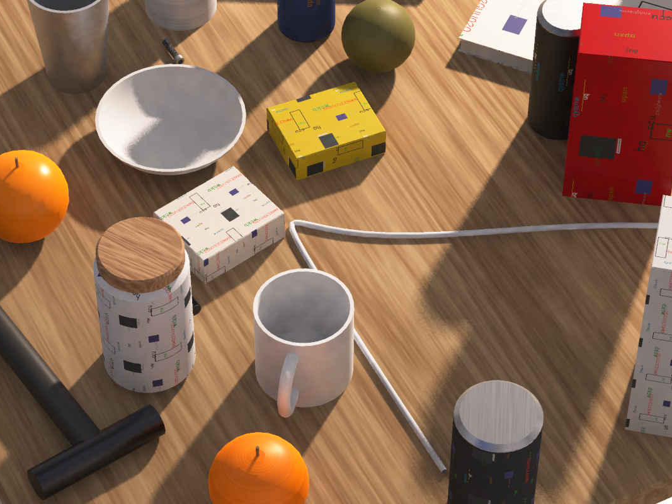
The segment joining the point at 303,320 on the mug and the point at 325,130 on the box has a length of 0.2 metres.
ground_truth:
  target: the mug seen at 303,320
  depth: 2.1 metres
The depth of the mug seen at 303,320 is 2.1 metres.
